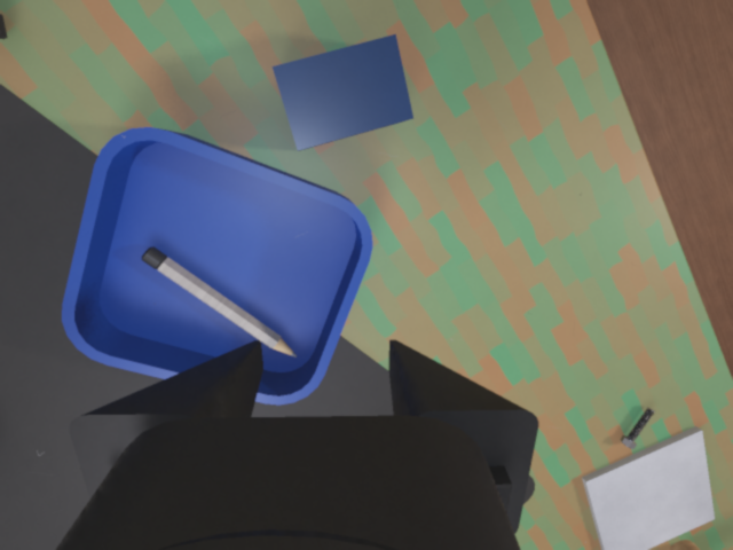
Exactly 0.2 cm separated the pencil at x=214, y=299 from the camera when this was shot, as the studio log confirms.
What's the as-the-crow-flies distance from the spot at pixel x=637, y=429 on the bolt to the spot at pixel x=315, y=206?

~0.249m.

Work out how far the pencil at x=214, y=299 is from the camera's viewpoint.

It looks closer to 0.196m, so I'd double-check that 0.2 cm.

